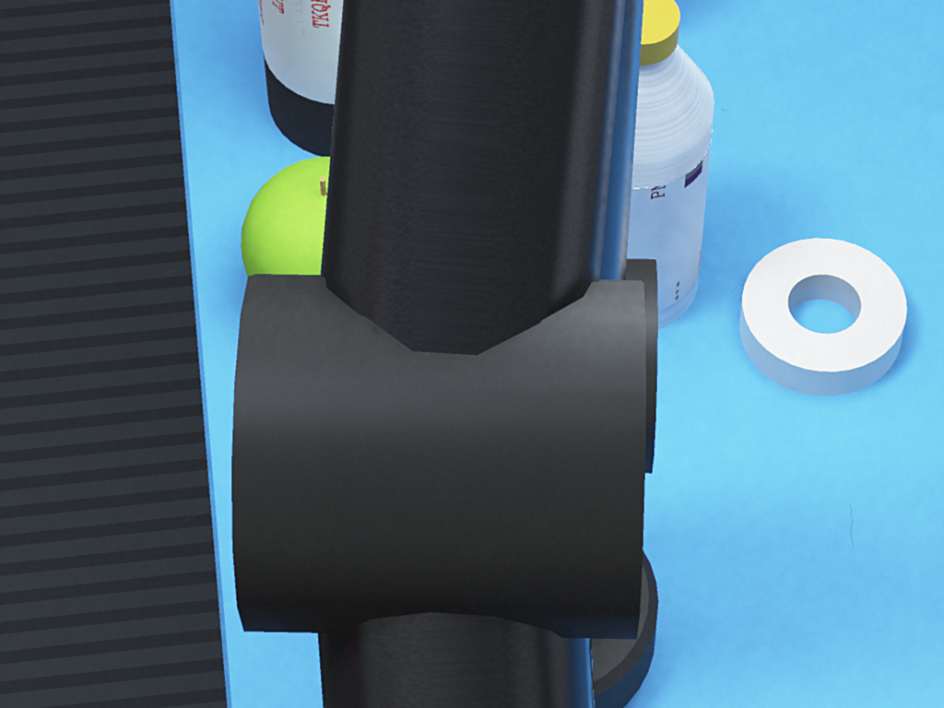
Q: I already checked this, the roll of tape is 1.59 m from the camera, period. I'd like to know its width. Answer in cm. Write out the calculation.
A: Depth ≈ 159.0 cm, as given
Endpoints: (741, 304), (902, 329)
Apparent span = √((902 − 741)² + (329 − 304)²) = 163 px
Focal length ≈ 3020 px
True span = depth × apparent span ÷ focal length = 159.0 × 163 ÷ 3020 = 8.6 cm
